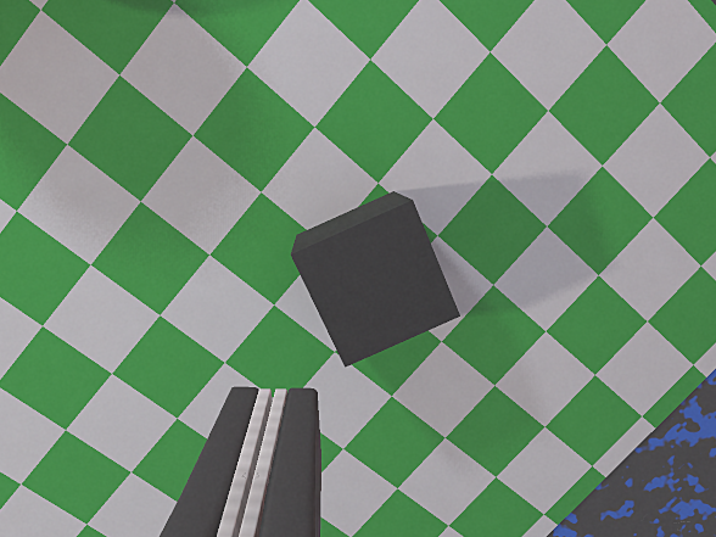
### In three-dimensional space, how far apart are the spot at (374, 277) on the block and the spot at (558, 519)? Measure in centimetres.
Straight-line distance, the spot at (374, 277) on the block to the spot at (558, 519): 18 cm.

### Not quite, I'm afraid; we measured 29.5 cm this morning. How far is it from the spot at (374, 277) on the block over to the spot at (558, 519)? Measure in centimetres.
The vector from the spot at (374, 277) on the block to the spot at (558, 519) has a length of 29.5 cm.

